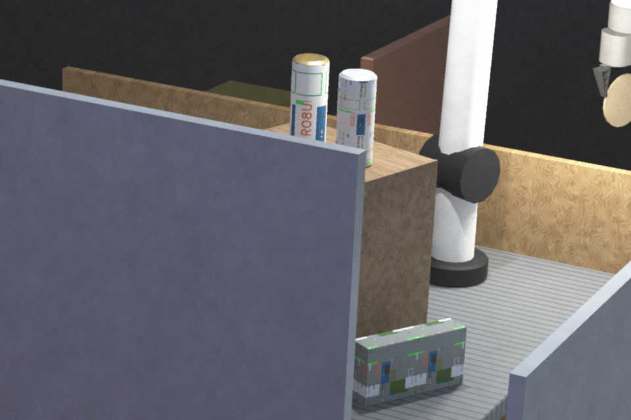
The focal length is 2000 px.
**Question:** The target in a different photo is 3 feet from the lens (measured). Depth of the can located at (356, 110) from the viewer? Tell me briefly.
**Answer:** Around 9.1 feet.

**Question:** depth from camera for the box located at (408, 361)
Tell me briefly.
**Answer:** The camera is 9.1 feet from the box located at (408, 361).

